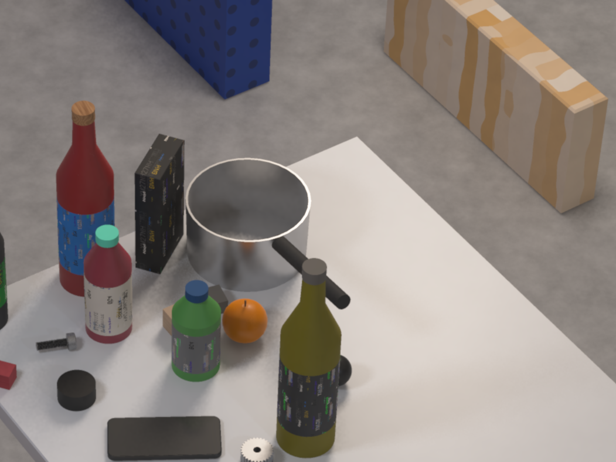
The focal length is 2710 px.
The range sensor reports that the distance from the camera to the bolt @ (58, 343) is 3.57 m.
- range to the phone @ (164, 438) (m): 3.46
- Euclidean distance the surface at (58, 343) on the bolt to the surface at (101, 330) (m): 0.06
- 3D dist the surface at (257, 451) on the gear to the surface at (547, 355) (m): 0.43
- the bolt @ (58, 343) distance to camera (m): 3.57
